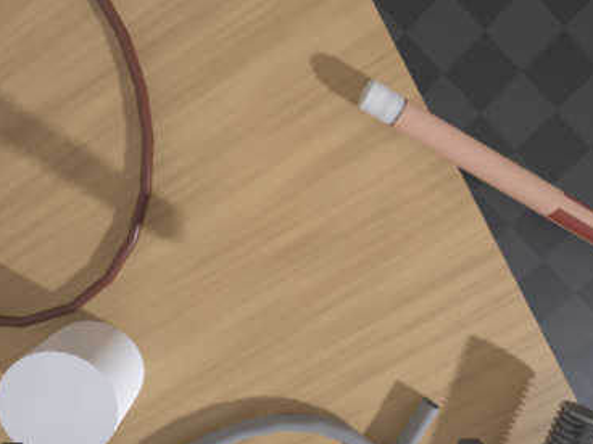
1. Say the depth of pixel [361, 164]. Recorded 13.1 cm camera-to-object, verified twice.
13.1 cm
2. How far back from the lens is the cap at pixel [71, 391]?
11.2 cm
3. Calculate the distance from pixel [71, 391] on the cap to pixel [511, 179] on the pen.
13.3 cm
